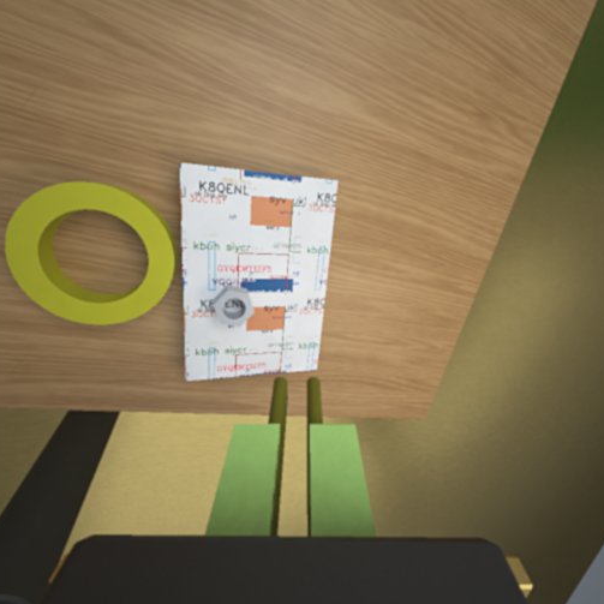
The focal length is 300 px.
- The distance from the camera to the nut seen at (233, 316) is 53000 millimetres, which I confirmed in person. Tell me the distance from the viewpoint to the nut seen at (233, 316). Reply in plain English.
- That 53000 millimetres doesn't fit this picture. I'd estimate 279 millimetres.
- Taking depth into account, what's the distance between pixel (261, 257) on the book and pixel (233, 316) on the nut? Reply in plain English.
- Just about 60 millimetres.
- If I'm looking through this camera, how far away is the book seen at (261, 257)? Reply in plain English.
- That's 277 millimetres.
